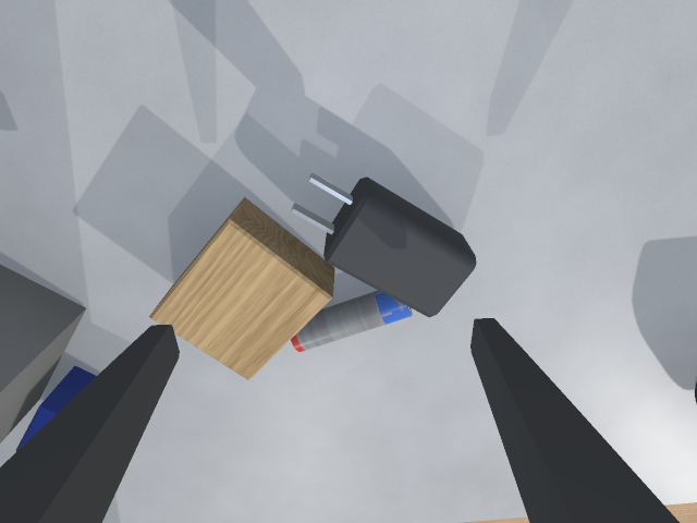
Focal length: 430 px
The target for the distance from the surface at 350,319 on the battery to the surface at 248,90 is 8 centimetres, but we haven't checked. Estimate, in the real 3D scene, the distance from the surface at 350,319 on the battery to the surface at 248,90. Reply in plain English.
roughly 9.2 centimetres
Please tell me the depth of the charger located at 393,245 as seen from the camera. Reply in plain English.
14.3 centimetres, roughly.
